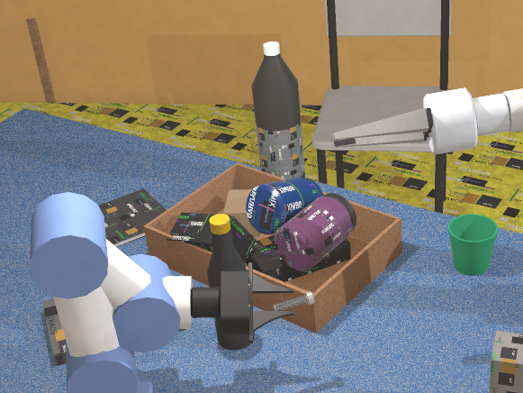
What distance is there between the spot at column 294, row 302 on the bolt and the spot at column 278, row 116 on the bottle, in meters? 0.5 m
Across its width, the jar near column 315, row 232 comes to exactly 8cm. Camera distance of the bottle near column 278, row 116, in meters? 1.69 m
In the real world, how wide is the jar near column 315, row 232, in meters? 0.08 m
